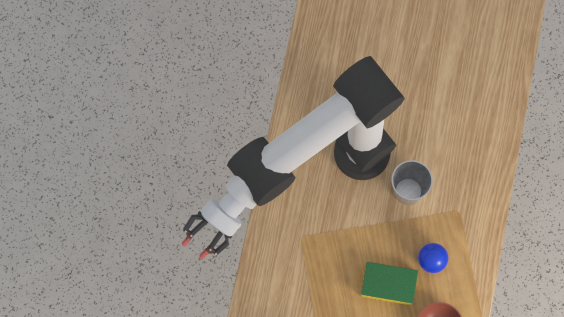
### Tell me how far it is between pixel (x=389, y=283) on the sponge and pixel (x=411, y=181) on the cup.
0.24 m

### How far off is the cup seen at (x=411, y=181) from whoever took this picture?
3.44 m

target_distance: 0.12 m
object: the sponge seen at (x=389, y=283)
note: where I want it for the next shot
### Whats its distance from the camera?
3.35 m

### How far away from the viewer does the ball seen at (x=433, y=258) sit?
3.33 m

